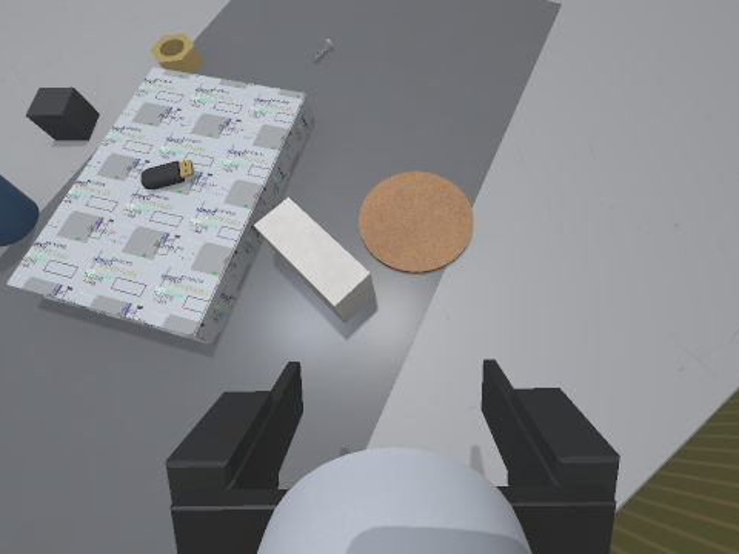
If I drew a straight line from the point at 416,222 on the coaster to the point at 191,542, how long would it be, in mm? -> 258 mm
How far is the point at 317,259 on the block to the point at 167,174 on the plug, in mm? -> 146 mm
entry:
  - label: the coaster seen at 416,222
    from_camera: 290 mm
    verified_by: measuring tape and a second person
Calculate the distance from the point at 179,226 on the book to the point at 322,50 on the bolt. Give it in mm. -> 221 mm
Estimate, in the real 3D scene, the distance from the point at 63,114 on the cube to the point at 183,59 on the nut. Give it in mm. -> 110 mm
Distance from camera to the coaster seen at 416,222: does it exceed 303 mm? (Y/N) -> N
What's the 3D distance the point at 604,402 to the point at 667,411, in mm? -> 38 mm
